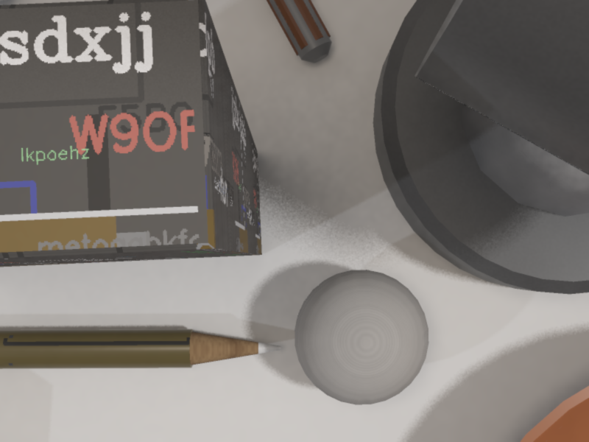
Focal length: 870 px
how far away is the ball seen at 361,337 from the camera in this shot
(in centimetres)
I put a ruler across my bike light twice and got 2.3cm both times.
25.8cm
